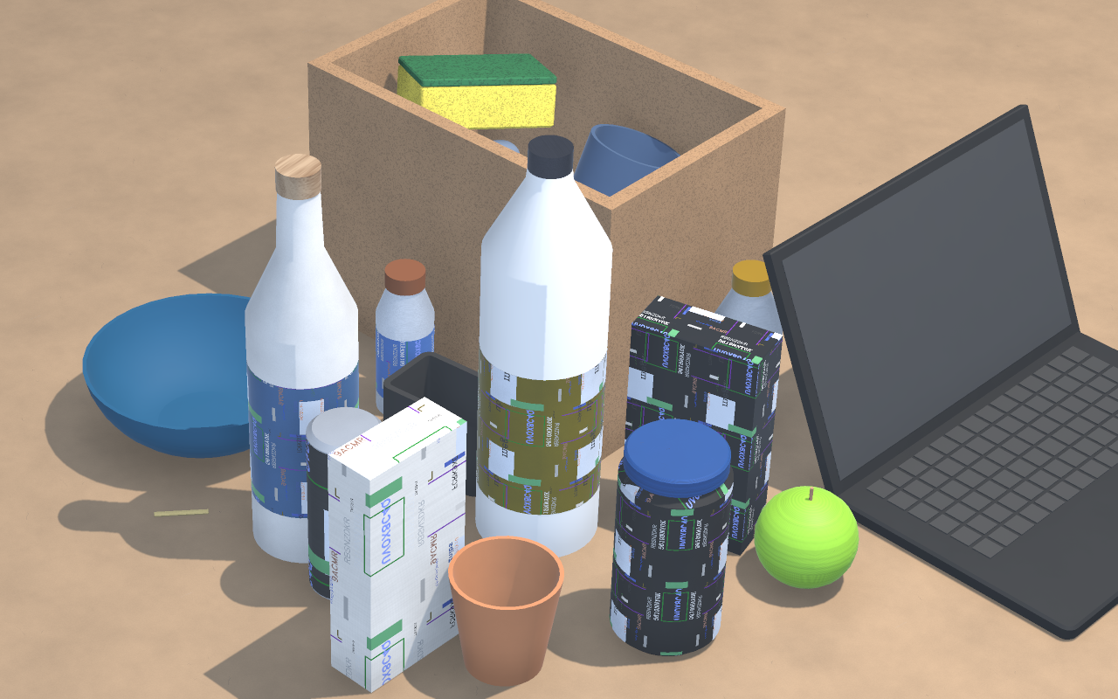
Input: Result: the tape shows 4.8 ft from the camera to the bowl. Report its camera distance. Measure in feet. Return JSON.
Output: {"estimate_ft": 4.8}
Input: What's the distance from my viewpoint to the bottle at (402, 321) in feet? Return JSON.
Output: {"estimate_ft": 4.6}
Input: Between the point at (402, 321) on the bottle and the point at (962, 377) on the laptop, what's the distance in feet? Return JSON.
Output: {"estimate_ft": 1}
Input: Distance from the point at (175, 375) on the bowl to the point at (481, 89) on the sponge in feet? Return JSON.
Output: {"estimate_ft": 0.7}
